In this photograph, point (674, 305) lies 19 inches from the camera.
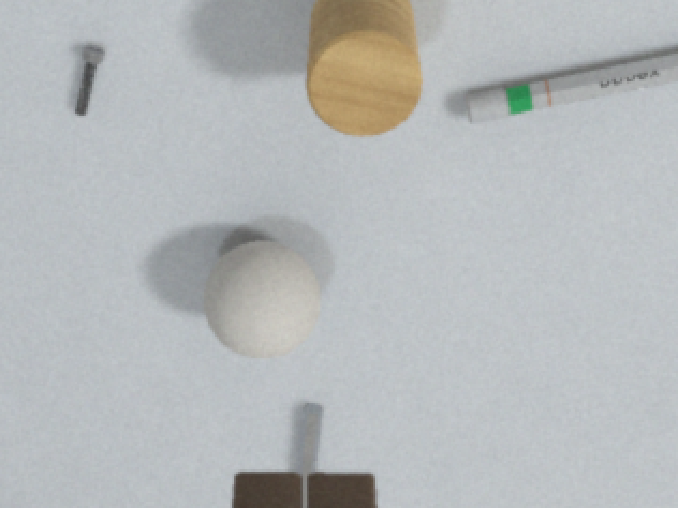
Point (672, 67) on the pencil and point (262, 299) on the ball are 7 inches apart.
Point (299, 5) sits 16 inches from the camera.
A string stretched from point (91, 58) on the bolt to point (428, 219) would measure 6 inches.
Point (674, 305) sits 19 inches from the camera.
